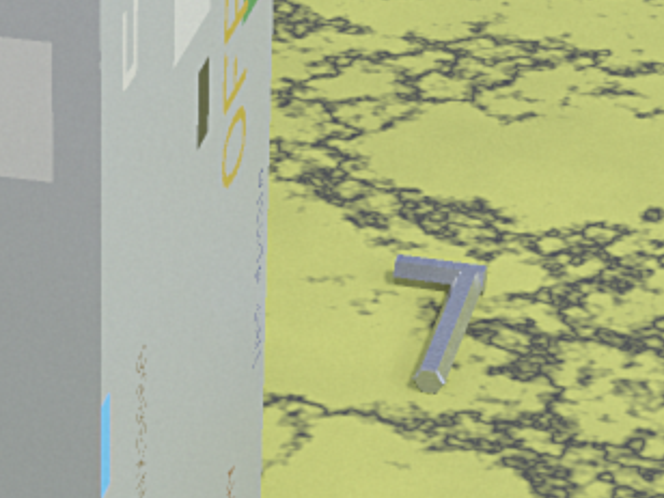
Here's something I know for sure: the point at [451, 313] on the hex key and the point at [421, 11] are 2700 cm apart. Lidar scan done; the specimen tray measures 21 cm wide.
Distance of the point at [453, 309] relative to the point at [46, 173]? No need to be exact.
Approx. 21 cm
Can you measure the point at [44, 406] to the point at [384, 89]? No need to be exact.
Approx. 29 cm
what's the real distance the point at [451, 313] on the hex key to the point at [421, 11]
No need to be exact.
About 15 cm, going by the photo. Is 2700 cm a typo?
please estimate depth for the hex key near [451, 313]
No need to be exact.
Approx. 59 cm
